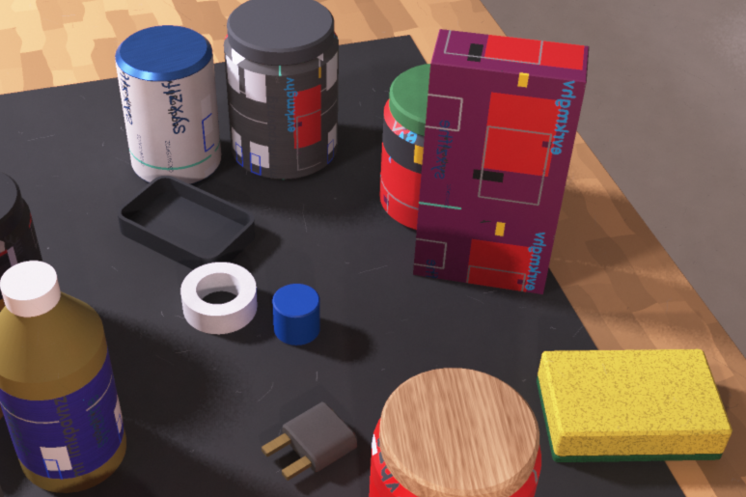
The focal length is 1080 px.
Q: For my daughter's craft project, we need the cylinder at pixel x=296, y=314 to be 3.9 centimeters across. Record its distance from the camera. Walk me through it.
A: Physical span ≈ 3.2 cm
Edge pixels: (273, 314), (319, 314)
Span in the image = 319 - 273 = 46 px
Distance = focal length * physical span / span in the image = 1080 * 3.2 / 46 = 75.1 cm
